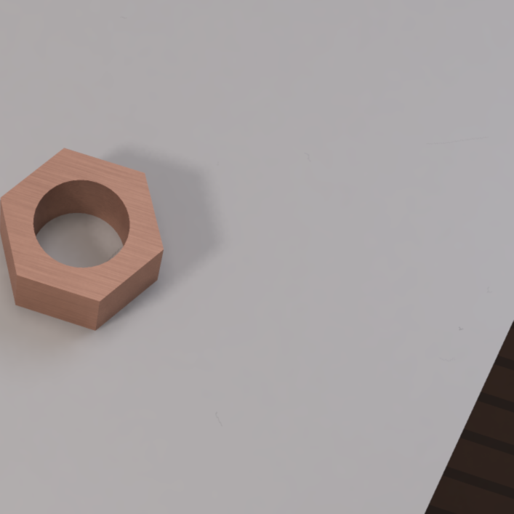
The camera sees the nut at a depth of 21.5 in.
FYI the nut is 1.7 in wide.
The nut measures 1.7 in across.
